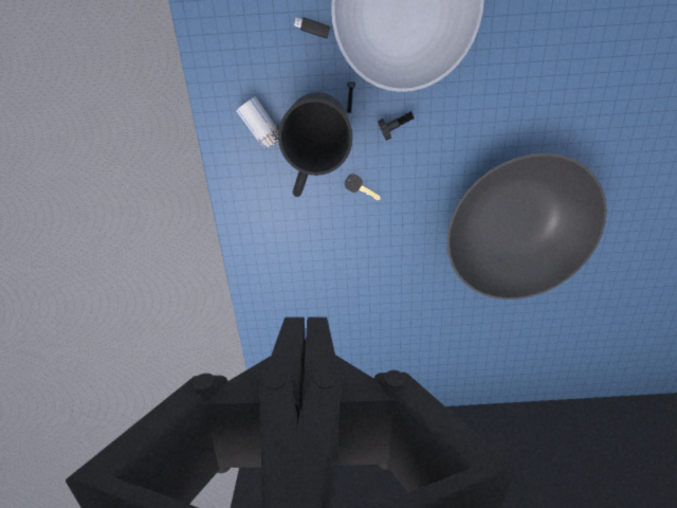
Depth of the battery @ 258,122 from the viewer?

415 mm

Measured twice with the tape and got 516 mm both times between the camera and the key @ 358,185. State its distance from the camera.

516 mm

